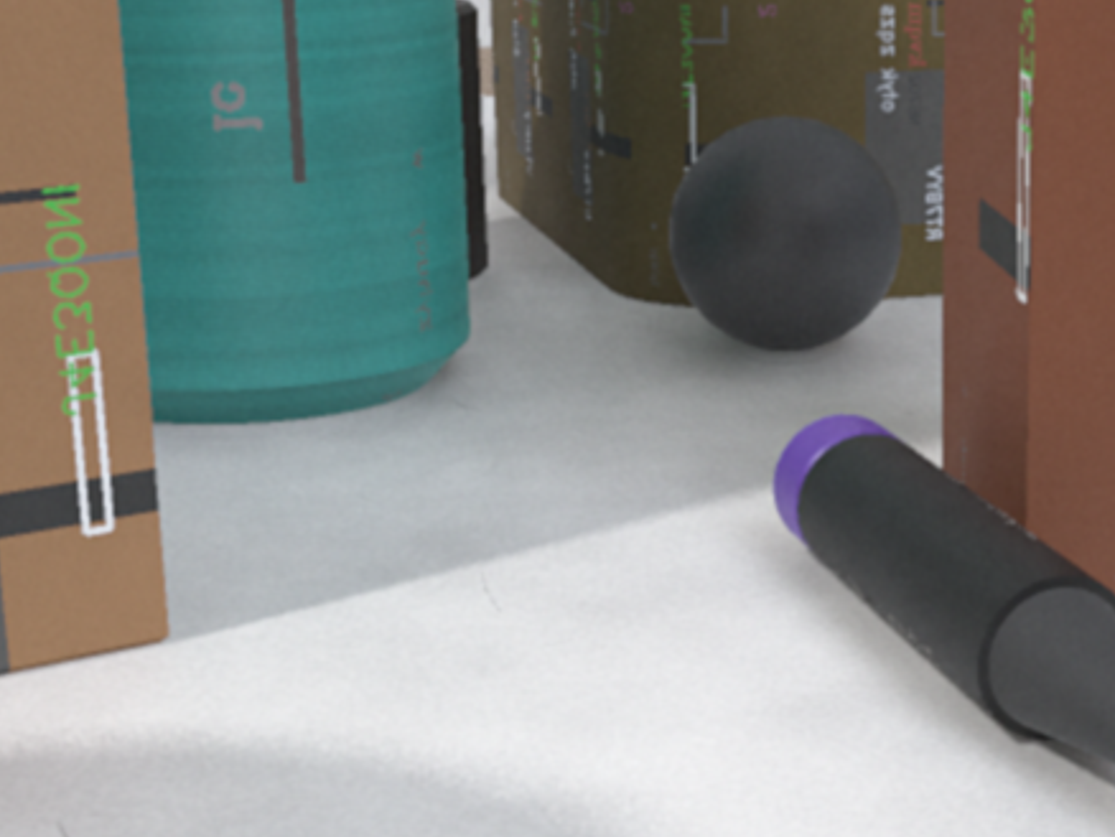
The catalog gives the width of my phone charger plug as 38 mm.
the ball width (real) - 32 mm.
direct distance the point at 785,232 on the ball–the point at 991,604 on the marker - 147 mm.
